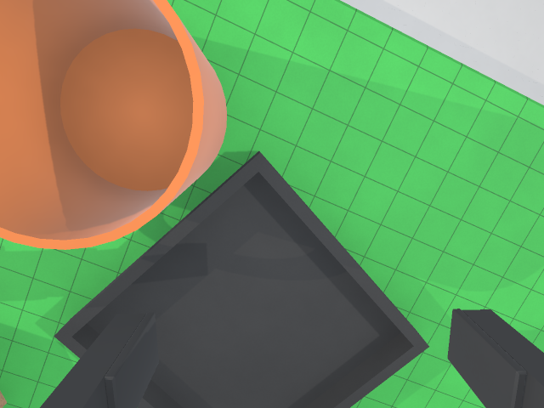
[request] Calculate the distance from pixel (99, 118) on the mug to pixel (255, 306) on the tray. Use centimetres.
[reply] 13.2 cm.
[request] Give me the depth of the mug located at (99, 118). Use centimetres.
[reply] 18 cm.
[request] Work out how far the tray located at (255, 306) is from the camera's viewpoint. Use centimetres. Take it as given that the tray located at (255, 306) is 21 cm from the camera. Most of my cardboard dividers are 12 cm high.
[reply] 21 cm.
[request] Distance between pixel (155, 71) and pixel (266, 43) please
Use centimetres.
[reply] 5.9 cm.
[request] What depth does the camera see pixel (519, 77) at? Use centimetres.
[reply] 106.5 cm.
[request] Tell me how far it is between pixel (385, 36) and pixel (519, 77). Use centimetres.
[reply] 115.3 cm.
